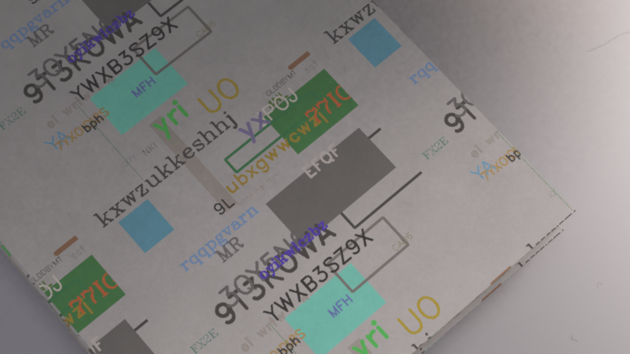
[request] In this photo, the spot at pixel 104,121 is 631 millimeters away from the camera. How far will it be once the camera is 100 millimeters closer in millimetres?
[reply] 531
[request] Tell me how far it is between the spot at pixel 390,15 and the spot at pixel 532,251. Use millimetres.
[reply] 129
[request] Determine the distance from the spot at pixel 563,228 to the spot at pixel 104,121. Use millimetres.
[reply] 206
